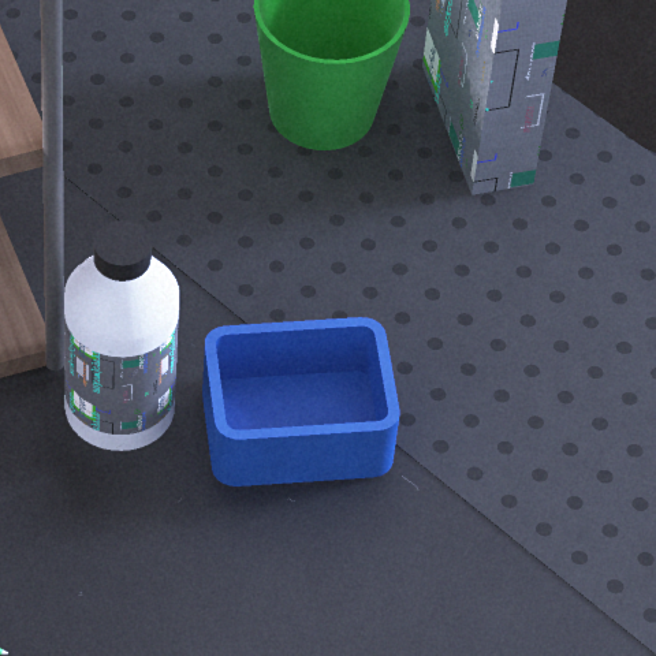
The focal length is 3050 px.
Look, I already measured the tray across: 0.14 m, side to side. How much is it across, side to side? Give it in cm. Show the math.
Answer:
Physical size = 14.0 cm (as stated)
There's nothing to calculate: the width is 14.0 cm.
